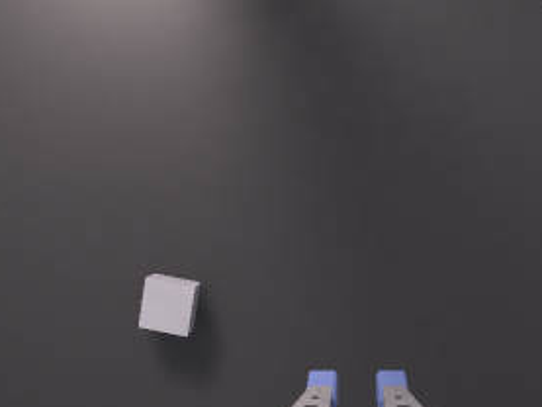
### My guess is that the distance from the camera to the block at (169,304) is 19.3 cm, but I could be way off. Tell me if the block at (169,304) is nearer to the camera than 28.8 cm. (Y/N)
N

